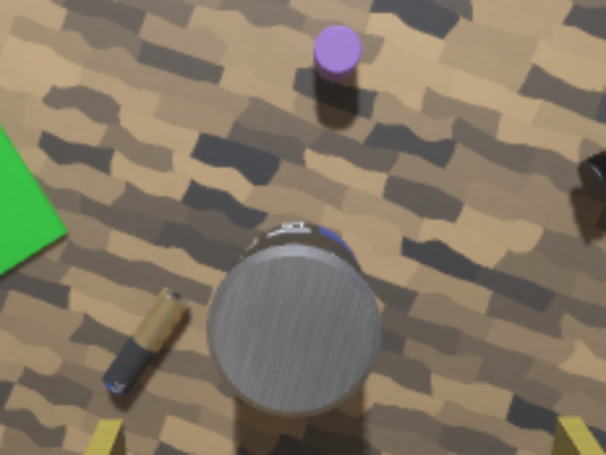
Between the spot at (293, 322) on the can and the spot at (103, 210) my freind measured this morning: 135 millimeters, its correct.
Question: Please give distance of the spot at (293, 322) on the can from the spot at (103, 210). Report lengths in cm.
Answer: 13.5 centimetres

